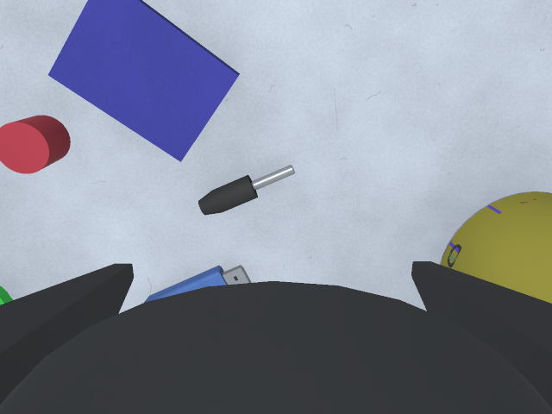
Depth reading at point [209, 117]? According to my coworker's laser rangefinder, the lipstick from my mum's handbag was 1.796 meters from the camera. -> The camera sees point [209, 117] at a depth of 0.138 meters.
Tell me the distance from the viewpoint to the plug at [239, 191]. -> In camera coordinates, the plug at [239, 191] has a depth of 0.158 meters.
